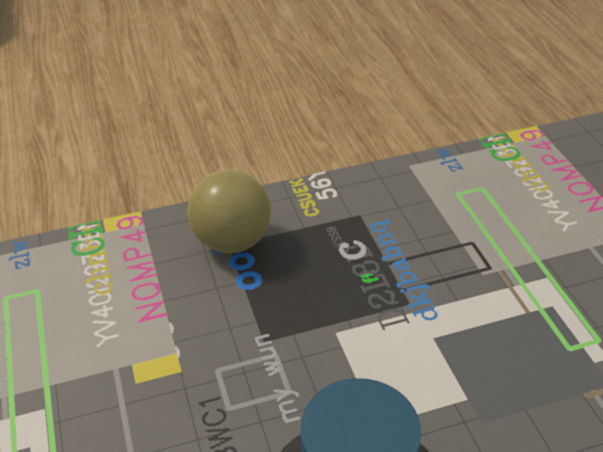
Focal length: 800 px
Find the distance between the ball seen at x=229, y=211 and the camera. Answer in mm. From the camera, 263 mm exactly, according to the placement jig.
263 mm from the camera.

